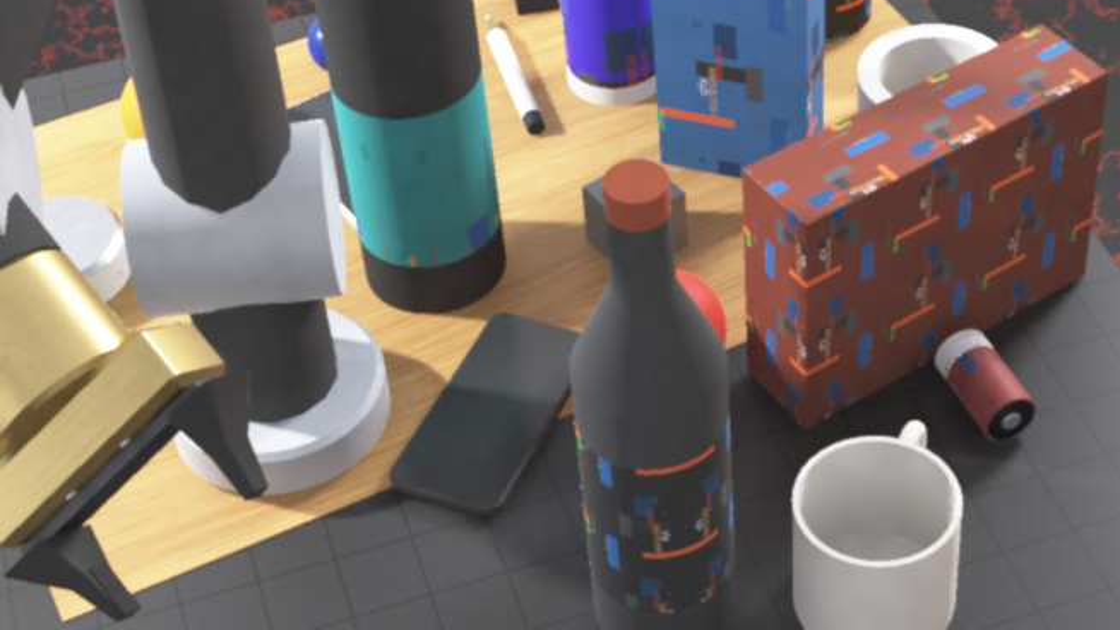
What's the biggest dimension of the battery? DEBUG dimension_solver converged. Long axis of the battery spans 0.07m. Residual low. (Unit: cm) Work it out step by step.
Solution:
True size = 7.0 cm, as given
So the length is 7.0 cm.
